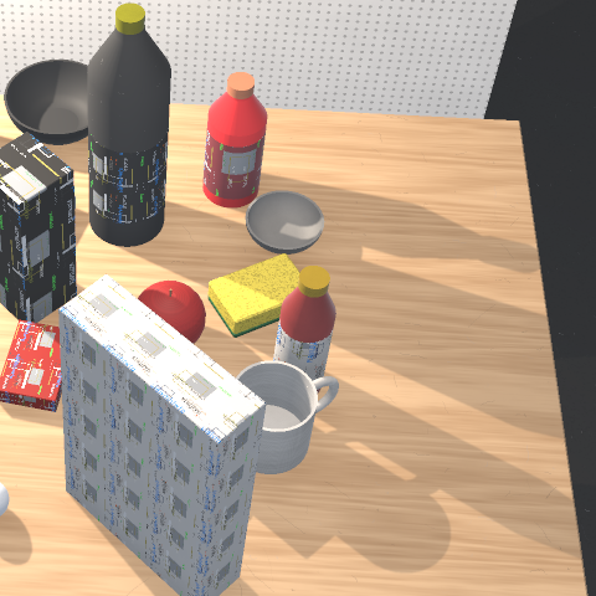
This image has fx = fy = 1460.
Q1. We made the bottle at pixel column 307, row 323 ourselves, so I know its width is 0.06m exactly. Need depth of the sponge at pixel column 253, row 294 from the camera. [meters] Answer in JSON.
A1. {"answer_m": 1.78}

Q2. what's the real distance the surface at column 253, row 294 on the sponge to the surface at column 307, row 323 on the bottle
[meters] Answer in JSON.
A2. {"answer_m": 0.18}

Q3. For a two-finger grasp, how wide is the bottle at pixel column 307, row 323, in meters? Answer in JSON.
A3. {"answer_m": 0.06}

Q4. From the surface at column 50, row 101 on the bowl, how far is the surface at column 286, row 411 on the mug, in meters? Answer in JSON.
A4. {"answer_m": 0.59}

